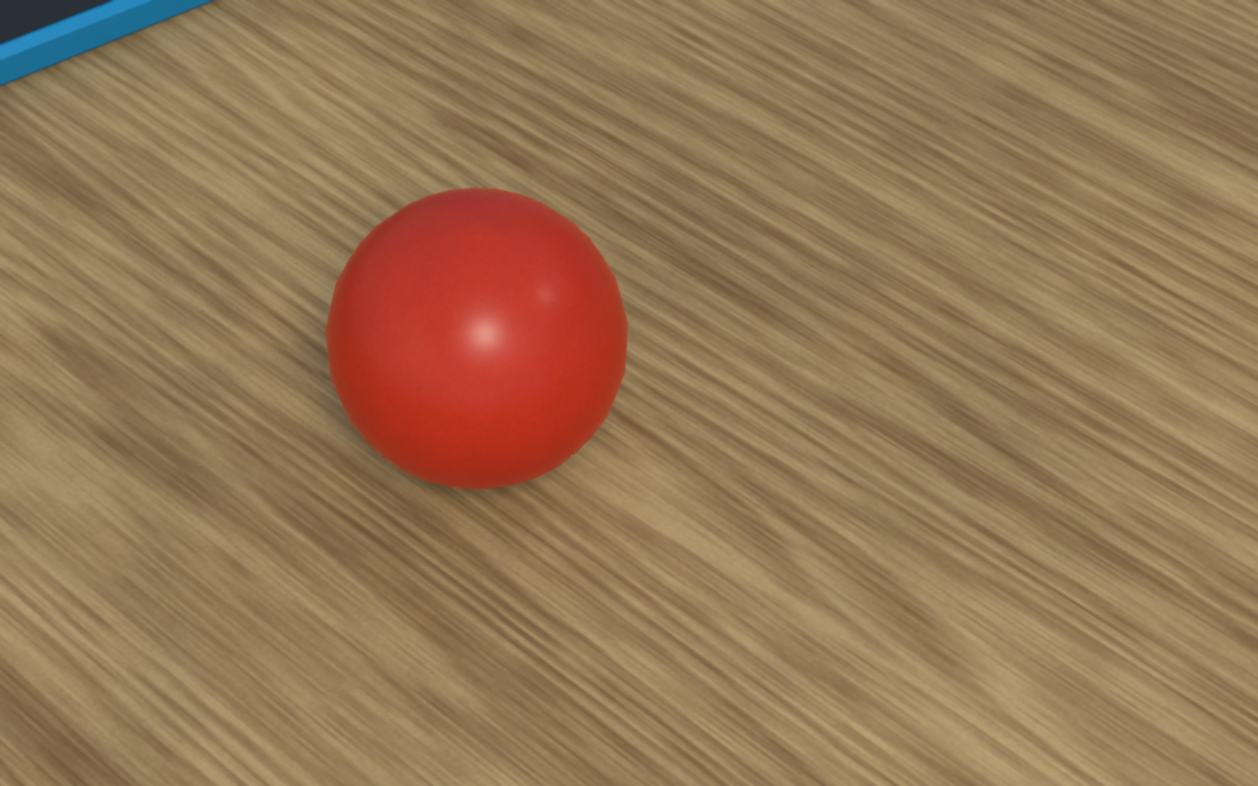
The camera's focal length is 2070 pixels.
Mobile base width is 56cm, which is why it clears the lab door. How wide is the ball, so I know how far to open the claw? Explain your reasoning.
Distance ≈ 28.7 cm
Edges: (326, 338), (626, 338)
Size in pixels = 626 - 326 = 300 px
True size = distance · size in pixels / focal length = 28.7 · 300 / 2070 = 4.2 cm
